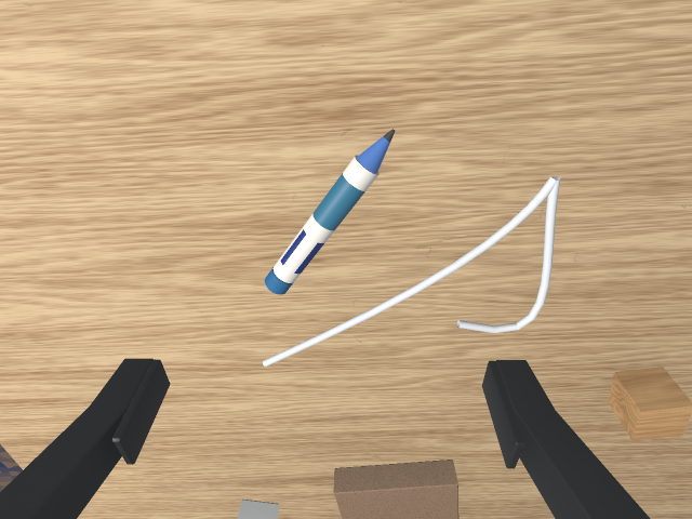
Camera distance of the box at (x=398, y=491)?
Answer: 0.334 m.
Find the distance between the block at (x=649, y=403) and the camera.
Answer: 0.264 m.
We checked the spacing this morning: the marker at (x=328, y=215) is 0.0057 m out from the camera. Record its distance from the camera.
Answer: That 0.0057 m doesn't fit this picture. I'd estimate 0.207 m.
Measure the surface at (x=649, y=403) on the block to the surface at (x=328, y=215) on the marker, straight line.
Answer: 0.238 m.
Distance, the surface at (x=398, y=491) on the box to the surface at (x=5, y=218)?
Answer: 0.327 m.
